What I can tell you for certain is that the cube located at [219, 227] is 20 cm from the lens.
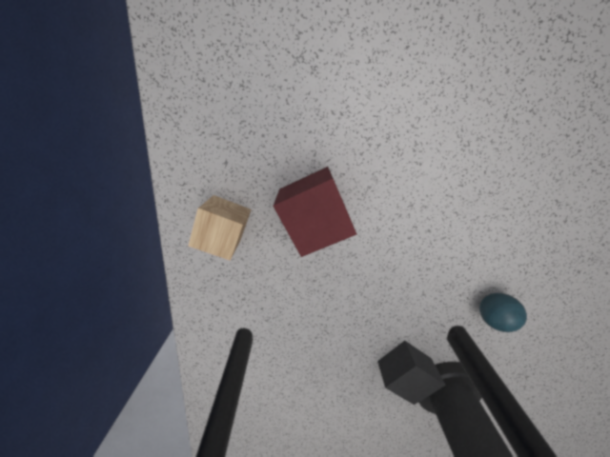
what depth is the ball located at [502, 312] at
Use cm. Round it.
approx. 24 cm
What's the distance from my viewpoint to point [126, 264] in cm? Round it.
approx. 67 cm
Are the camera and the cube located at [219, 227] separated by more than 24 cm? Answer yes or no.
no
